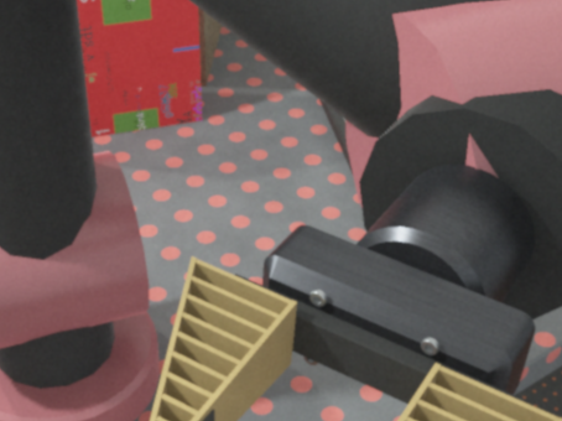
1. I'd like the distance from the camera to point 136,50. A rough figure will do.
Close to 90 centimeters.
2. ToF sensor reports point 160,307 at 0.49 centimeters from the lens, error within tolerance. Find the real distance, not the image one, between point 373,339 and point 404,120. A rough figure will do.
That's roughly 8 centimeters.
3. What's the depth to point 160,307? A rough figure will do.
0.49 centimeters can't be right. It looks like about 77 centimeters.
